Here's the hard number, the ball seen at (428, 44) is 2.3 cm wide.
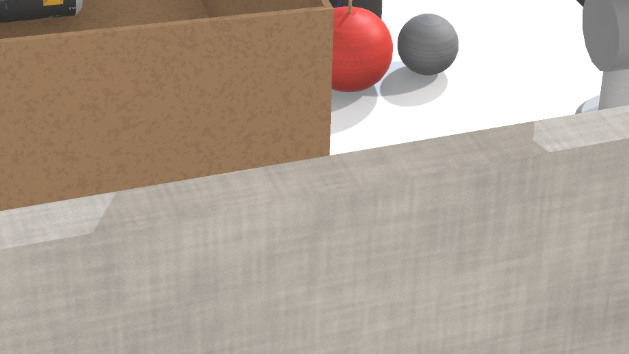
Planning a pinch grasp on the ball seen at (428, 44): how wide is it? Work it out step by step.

Physical size = 2.3 cm (your figure)
There's nothing to calculate: the width is 2.3 cm.
